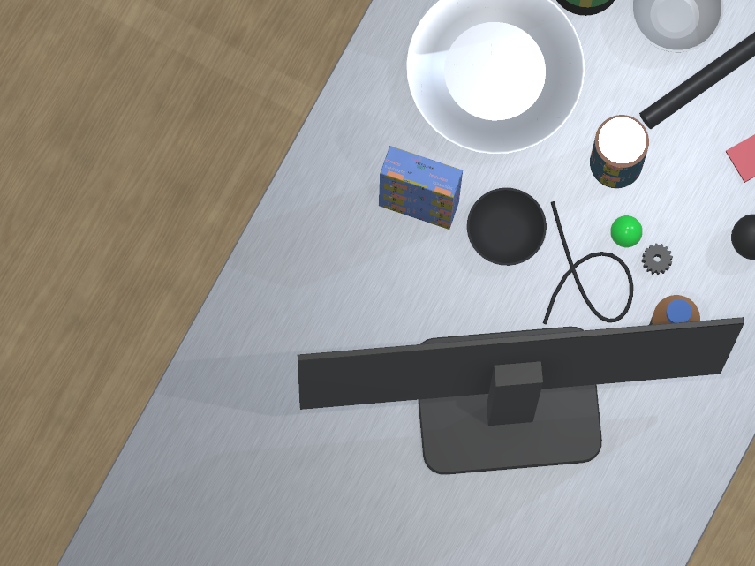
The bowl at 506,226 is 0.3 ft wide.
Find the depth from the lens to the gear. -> approx. 16.8 ft
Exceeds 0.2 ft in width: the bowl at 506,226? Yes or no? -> yes
